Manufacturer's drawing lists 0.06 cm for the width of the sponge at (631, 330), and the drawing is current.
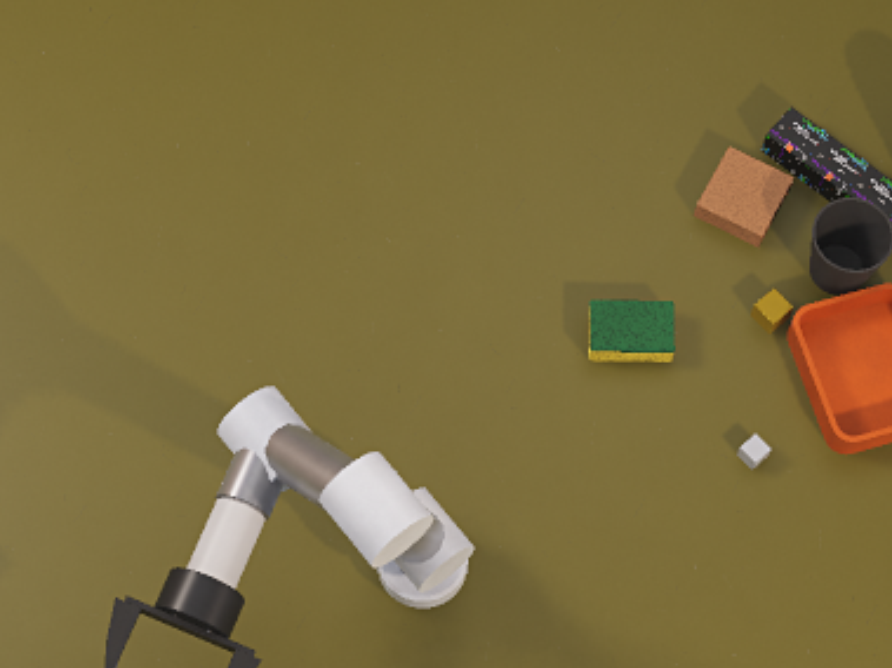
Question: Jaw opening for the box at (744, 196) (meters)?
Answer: 0.08 m

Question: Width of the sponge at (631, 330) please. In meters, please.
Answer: That 0.06 cm doesn't fit this picture. I'd estimate 0.06 m.

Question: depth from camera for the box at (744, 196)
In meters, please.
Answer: 2.31 m

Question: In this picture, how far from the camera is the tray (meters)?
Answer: 2.27 m

